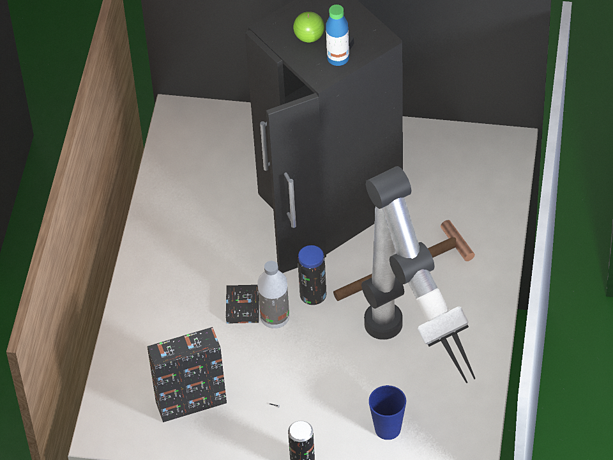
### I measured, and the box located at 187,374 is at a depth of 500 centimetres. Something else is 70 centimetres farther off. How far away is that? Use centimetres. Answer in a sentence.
It works out to 570 centimetres.

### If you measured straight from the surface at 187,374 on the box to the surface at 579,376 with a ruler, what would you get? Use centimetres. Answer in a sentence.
A string stretched from the surface at 187,374 on the box to the surface at 579,376 would measure 140 centimetres.

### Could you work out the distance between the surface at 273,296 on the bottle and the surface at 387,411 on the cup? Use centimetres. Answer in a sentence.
A straight line from the surface at 273,296 on the bottle to the surface at 387,411 on the cup would be 36 centimetres long.

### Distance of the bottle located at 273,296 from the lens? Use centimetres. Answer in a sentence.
The distance between the lens and the bottle located at 273,296 is 516 centimetres.

